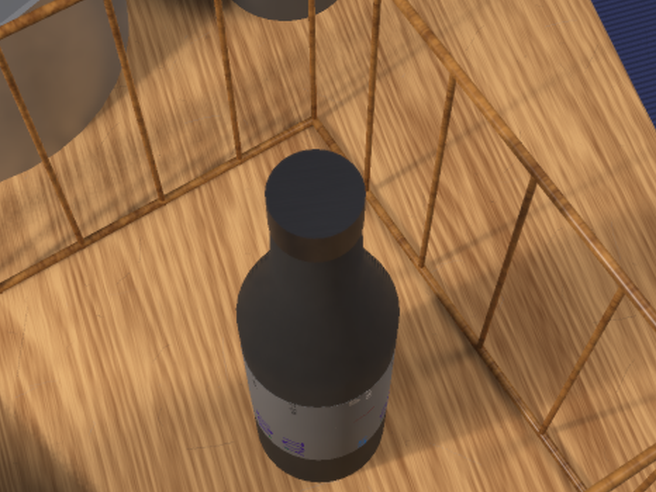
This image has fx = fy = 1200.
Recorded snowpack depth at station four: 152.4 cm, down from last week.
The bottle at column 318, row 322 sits 40.3 cm from the camera.
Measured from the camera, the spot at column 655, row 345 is 58.1 cm away.
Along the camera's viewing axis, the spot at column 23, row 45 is 54 cm out.
